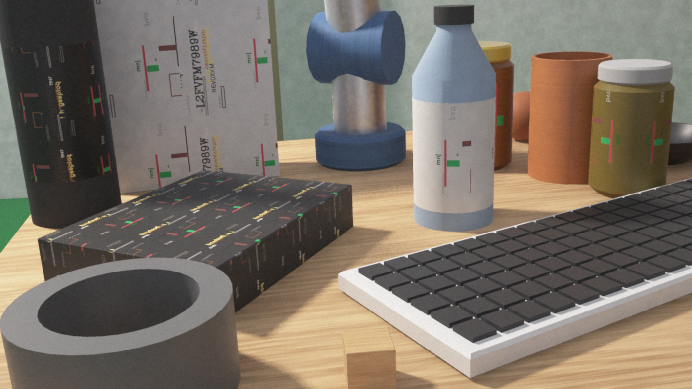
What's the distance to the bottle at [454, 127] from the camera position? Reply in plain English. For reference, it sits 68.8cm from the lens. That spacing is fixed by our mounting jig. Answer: That's given as 68.8cm.
